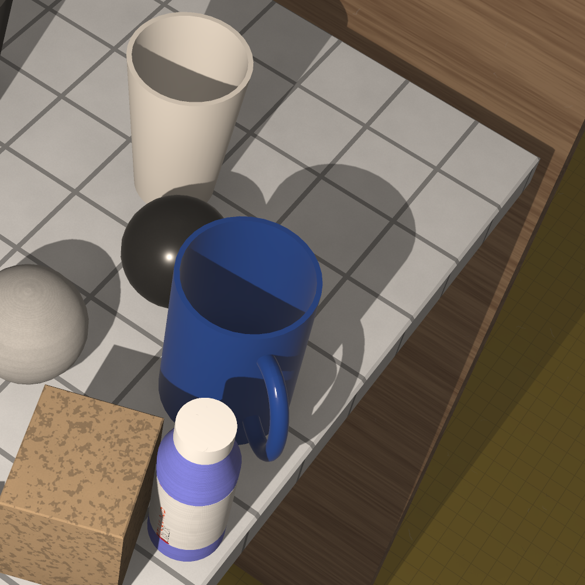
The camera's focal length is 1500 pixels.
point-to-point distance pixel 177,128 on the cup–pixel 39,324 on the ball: 14 cm
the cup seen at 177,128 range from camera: 85 cm
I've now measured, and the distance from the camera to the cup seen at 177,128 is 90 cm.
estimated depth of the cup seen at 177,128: 90 cm
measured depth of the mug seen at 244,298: 90 cm
